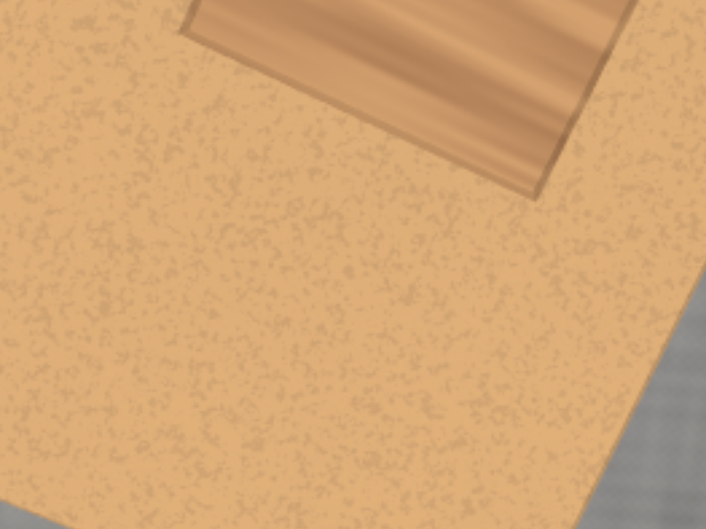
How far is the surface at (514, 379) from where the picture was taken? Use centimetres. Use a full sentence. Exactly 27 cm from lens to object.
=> In camera coordinates, the surface at (514, 379) has a depth of 27 cm.
